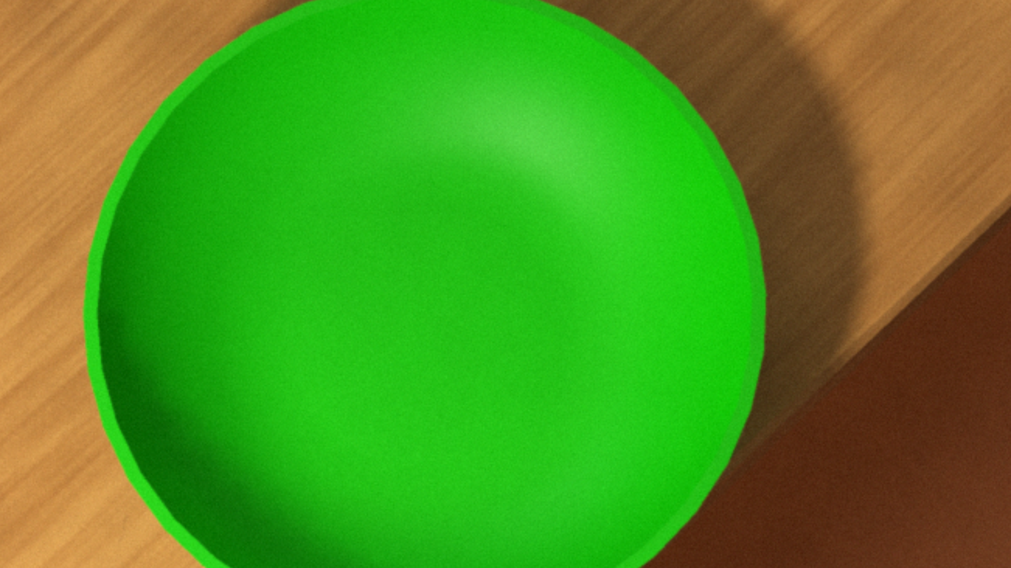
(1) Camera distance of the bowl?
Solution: It's 68.7 centimeters away.
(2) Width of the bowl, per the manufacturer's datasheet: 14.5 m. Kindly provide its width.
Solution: Roughly 14.5 centimeters. The 14.5 m figure must have the wrong number or unit.
